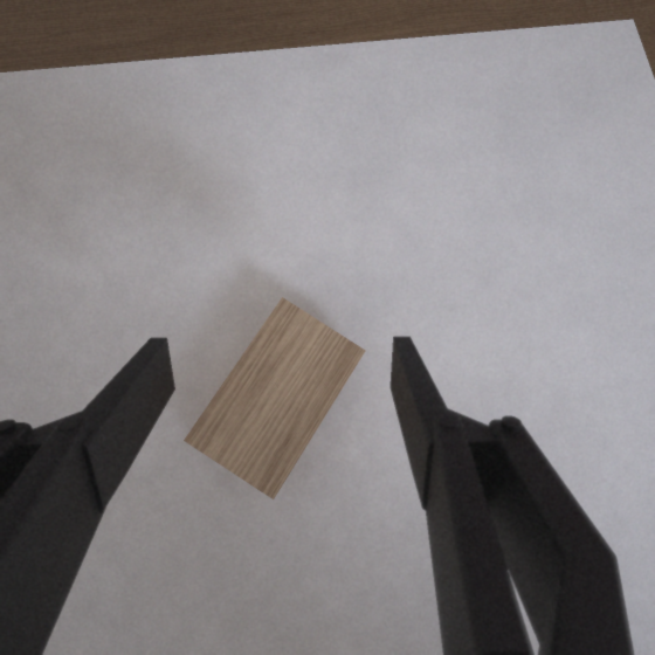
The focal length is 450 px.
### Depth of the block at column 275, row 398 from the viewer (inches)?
8.9

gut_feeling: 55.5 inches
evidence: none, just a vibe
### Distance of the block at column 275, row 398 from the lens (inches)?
8.9

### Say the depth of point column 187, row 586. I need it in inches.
9.2

